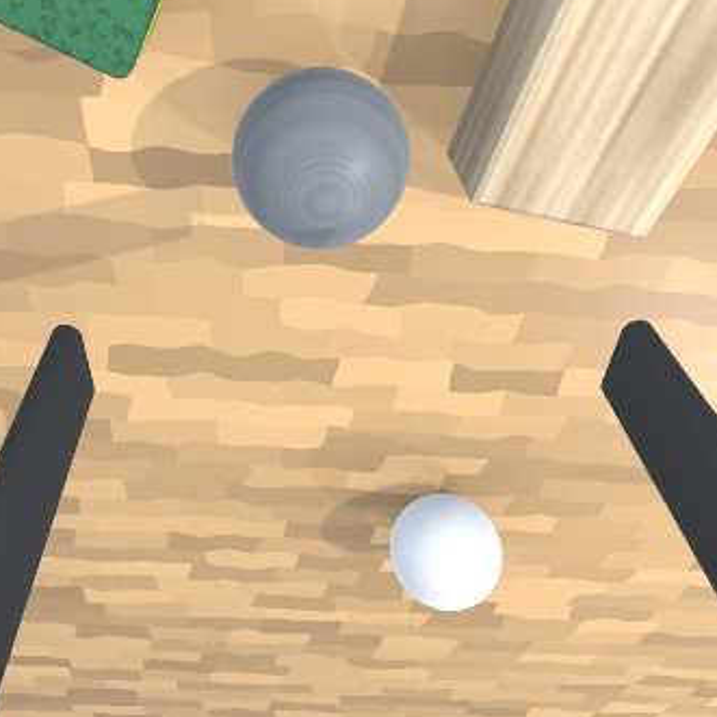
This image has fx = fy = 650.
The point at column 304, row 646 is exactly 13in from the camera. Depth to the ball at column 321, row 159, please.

4.7in

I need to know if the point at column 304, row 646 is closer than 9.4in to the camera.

no

